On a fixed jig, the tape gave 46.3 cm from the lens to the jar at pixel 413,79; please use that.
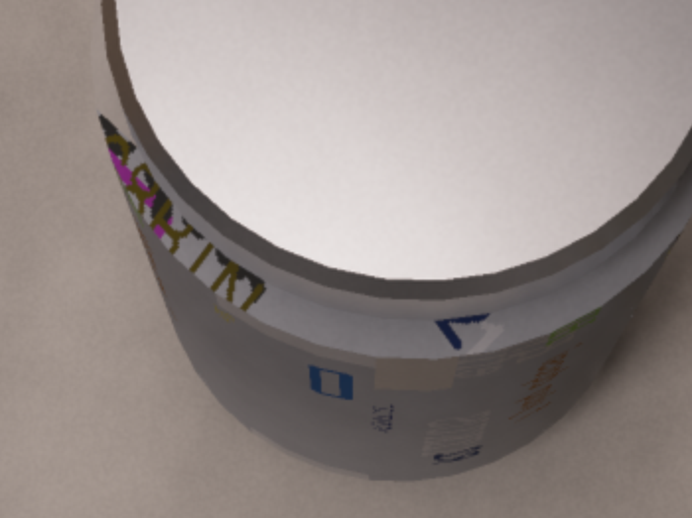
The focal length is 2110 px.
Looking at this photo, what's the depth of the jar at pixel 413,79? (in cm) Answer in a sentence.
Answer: You said it's 46.3 cm.
